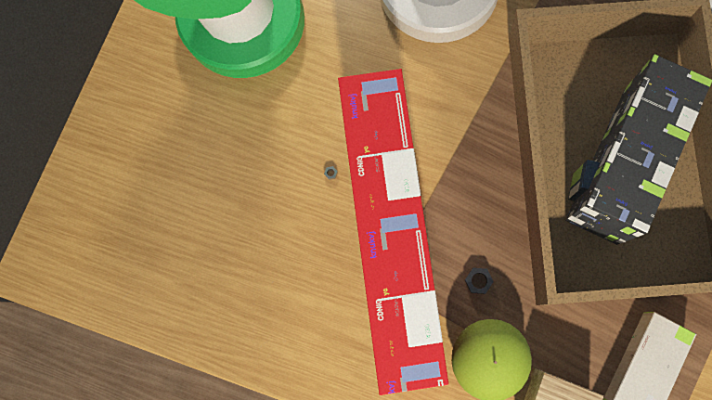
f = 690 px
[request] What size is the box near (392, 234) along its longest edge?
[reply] 25.6 cm.
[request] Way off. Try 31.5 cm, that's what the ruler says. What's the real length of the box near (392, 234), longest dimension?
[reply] 31.5 cm.
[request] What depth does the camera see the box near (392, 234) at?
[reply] 67.6 cm.
